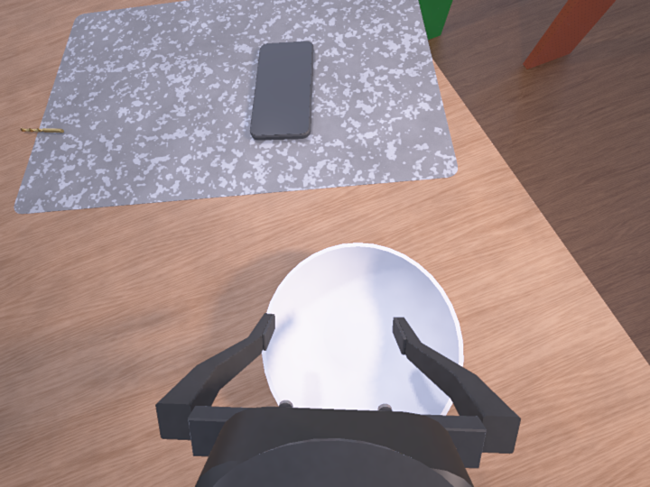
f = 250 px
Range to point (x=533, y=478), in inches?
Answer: 7.7
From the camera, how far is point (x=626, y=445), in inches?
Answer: 7.7
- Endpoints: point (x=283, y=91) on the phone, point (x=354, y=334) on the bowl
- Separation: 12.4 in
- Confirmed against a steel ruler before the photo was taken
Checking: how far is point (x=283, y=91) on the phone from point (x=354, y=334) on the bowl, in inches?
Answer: 12.4
